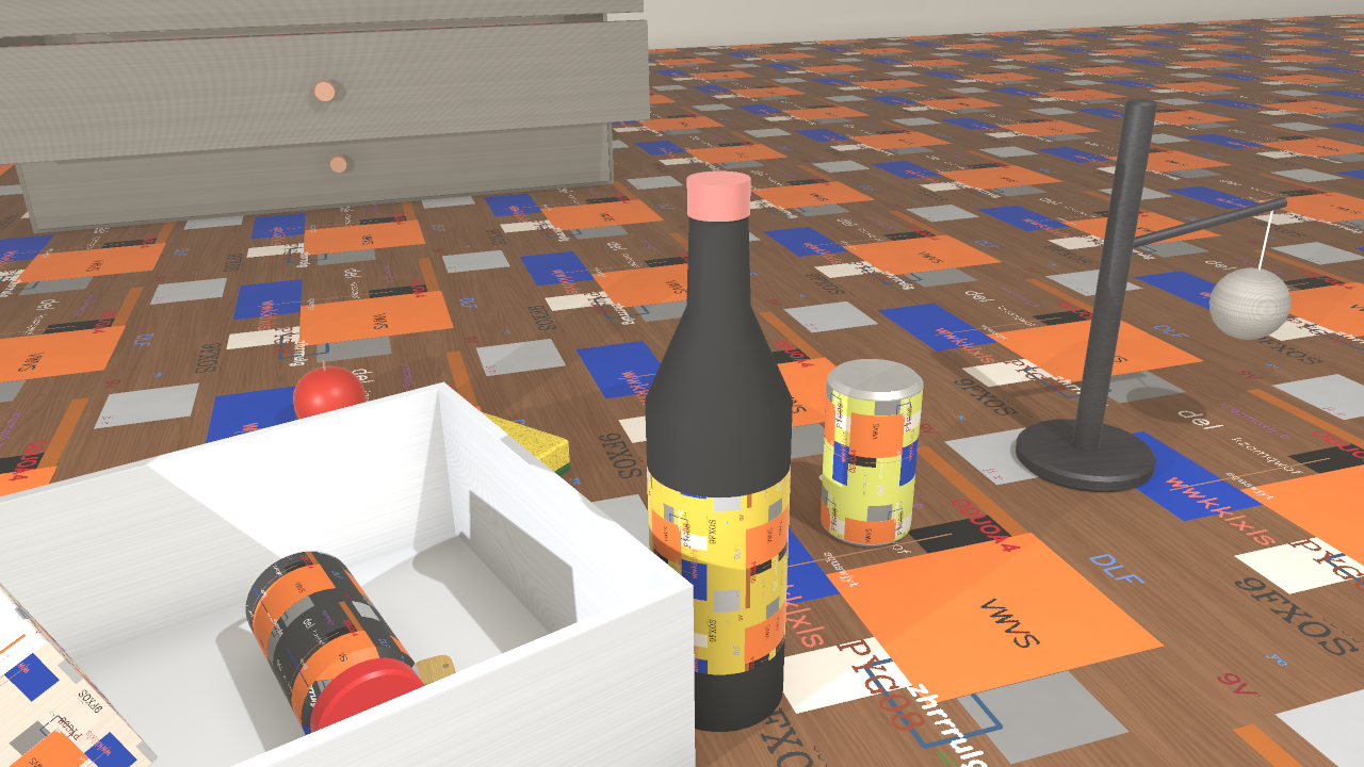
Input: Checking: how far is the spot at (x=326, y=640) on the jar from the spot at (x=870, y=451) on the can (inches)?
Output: Approximately 14.4 inches
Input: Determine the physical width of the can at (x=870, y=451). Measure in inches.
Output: Approximately 2.5 inches
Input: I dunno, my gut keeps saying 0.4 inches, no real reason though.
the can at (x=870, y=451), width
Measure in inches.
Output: Approximately 2.5 inches
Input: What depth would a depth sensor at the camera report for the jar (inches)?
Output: Approximately 21.6 inches
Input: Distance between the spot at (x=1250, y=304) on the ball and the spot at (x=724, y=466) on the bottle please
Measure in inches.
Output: Approximately 20.2 inches
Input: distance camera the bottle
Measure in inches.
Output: Approximately 19.9 inches
